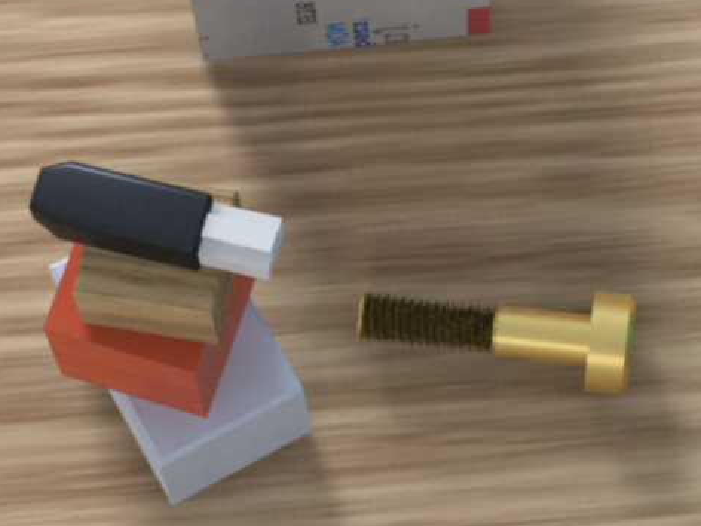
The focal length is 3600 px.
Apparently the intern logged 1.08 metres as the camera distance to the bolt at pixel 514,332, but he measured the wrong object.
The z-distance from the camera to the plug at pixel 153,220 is 0.74 metres.
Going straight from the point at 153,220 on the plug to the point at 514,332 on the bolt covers 0.11 metres.
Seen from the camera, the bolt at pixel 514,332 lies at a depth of 0.82 metres.
